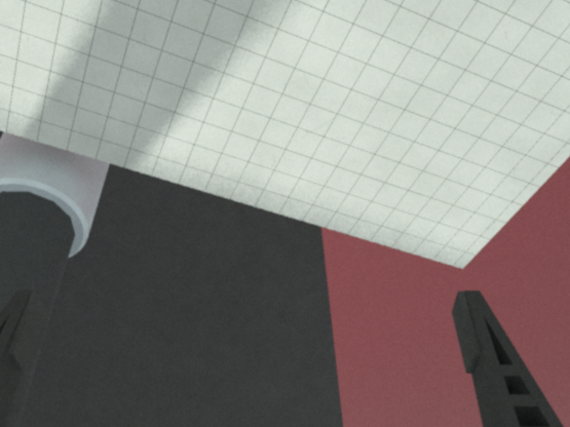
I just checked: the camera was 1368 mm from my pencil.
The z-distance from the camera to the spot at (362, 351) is 2175 mm.
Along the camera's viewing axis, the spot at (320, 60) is 388 mm out.
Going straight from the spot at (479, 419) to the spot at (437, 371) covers 455 mm.
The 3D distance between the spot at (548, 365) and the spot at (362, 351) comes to 732 mm.
